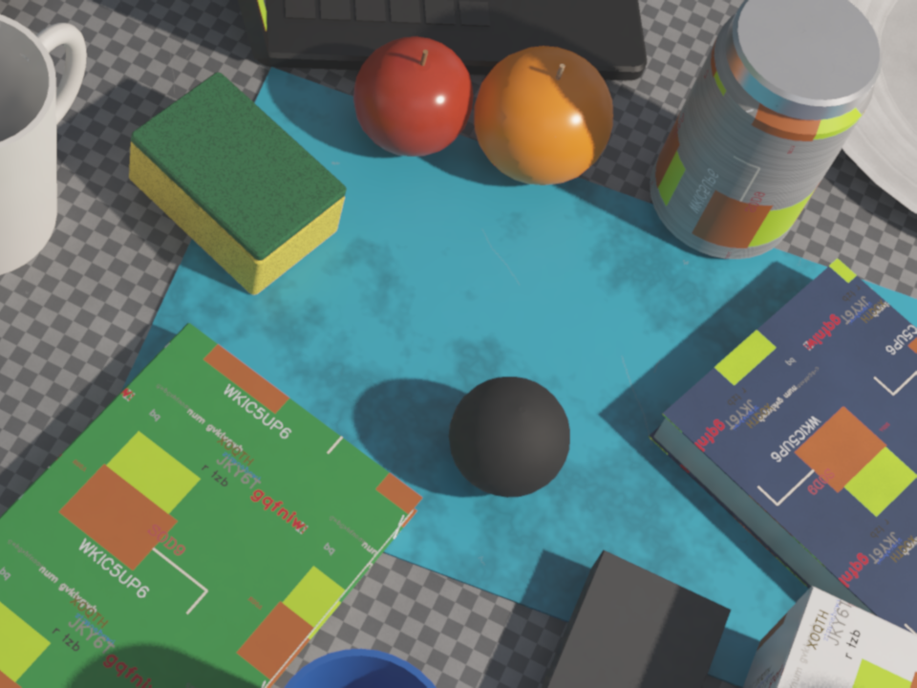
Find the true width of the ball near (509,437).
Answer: Approximately 5.5 centimetres
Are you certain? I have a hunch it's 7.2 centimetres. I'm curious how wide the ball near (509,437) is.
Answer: Approximately 5.5 centimetres
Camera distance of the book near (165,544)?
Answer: Approximately 85.7 centimetres
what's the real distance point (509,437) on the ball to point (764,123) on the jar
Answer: Approximately 18.9 centimetres
